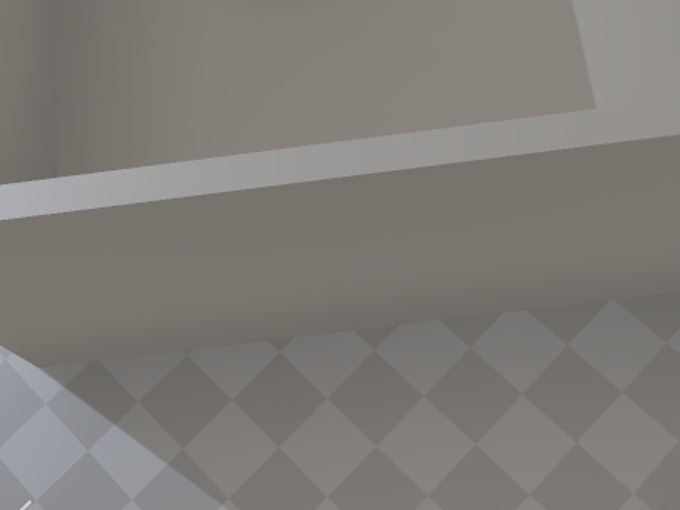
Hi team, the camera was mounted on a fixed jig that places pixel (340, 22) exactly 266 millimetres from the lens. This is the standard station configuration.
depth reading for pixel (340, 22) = 266 millimetres.
